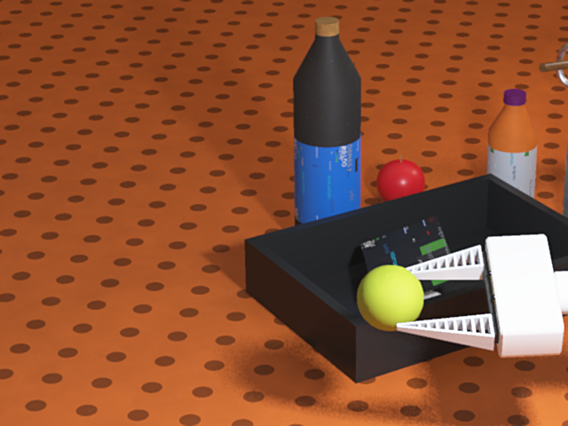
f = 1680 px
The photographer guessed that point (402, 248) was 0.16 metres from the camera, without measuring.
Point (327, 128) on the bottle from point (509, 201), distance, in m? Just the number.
0.27
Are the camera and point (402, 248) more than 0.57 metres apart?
yep
